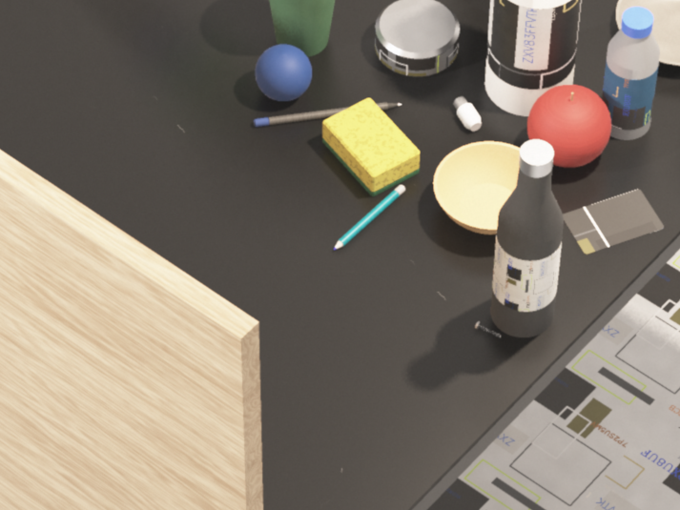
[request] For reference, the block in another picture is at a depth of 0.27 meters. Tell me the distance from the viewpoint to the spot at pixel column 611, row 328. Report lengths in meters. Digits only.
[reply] 3.8
